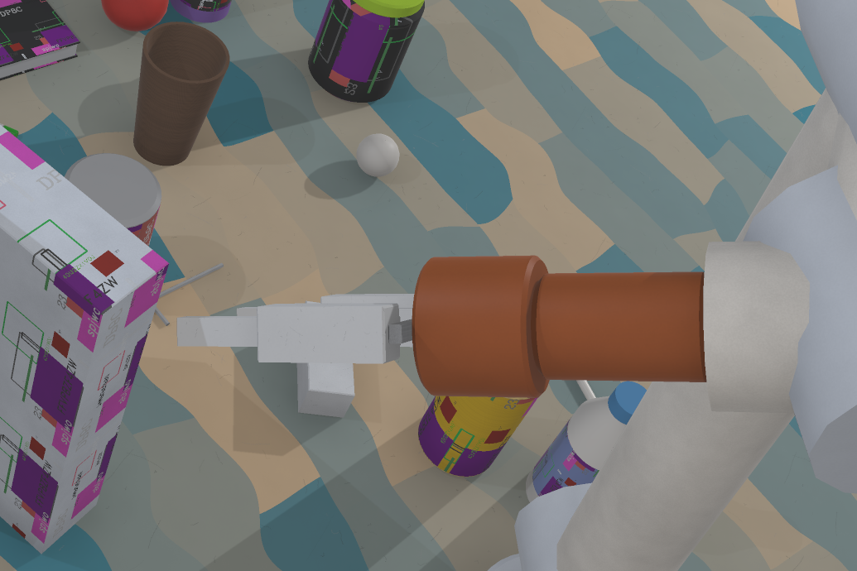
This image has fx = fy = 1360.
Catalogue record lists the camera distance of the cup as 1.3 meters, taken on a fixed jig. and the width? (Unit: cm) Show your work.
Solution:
Depth ≈ 130.0 cm (from the question)
Opposite edges: (138, 90), (214, 98)
Apparent size = sqrt((214 - 138)^2 + (98 - 90)^2) = 76 px
Actual size = depth * apparent size / focal length = 130.0 * 76 / 1360 = 7.3 cm
